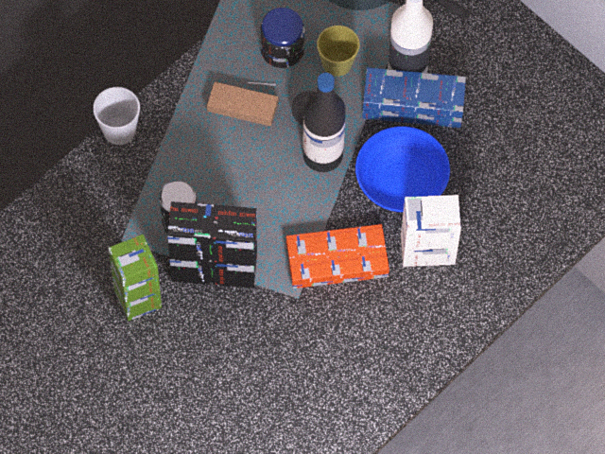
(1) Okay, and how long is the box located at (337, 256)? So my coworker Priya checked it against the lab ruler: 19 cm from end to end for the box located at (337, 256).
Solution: 19 cm.
